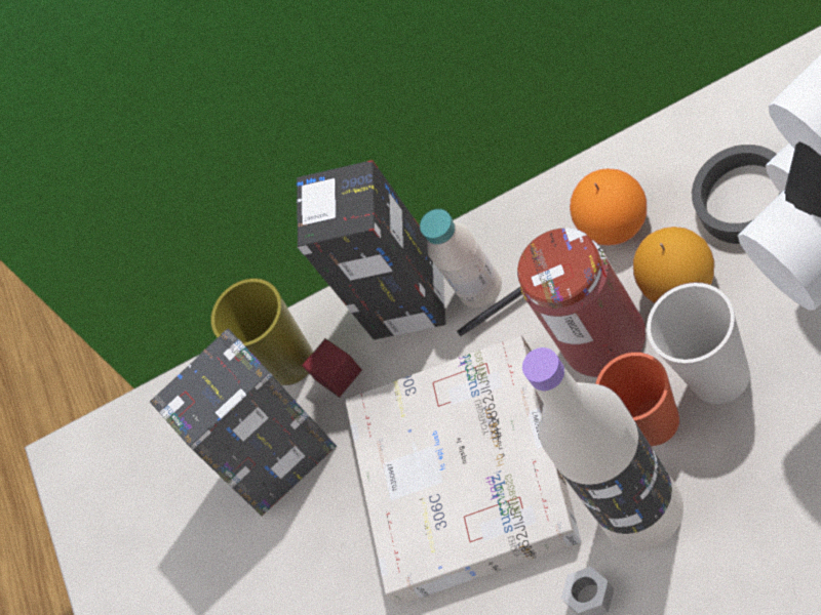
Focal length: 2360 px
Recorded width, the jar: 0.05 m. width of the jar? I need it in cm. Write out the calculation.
Physical span = 5.0 cm (as stated)
So the width is 5.0 cm.
